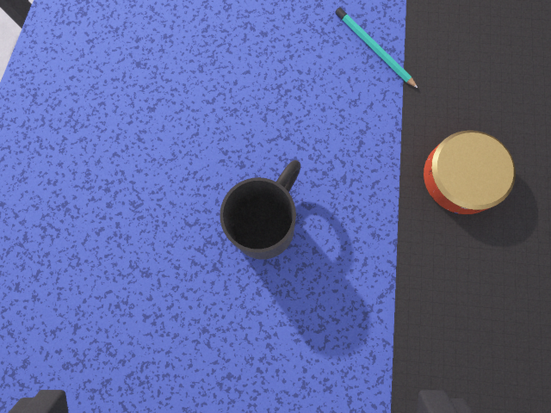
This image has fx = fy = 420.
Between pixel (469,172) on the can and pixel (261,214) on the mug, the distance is 220 mm.
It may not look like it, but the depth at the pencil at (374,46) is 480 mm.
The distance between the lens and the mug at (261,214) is 449 mm.
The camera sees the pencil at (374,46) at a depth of 480 mm.
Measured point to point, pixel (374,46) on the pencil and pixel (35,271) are 451 mm apart.
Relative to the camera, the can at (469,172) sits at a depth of 420 mm.
